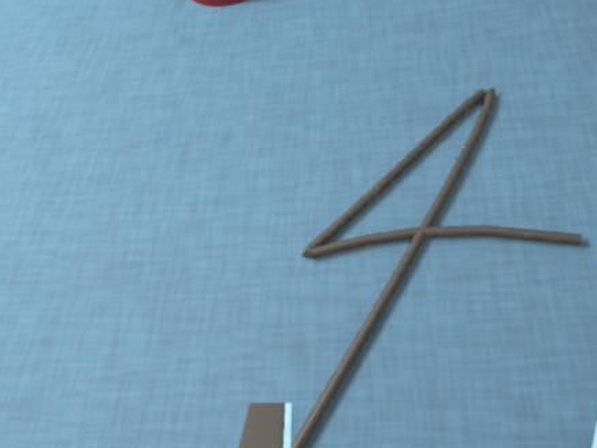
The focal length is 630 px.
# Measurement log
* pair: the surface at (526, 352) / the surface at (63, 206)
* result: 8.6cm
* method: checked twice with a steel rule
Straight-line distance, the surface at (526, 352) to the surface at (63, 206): 8.6cm.
